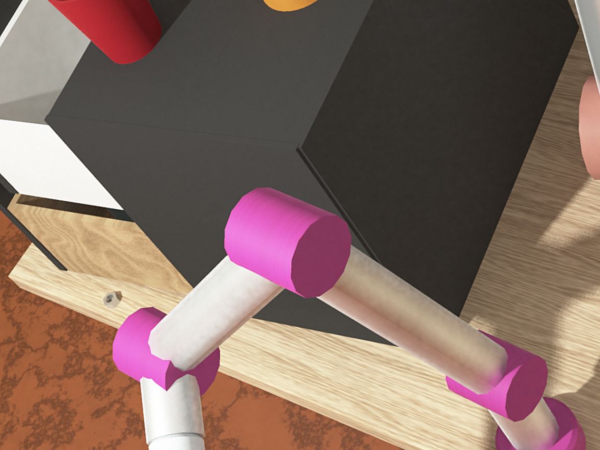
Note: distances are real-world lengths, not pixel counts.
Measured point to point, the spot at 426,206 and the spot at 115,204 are 0.32 m apart.
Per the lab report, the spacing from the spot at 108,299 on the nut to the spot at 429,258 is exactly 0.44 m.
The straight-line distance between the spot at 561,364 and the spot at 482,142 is 0.24 m.
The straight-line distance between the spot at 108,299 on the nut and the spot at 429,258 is 0.44 m.
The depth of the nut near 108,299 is 1.72 m.
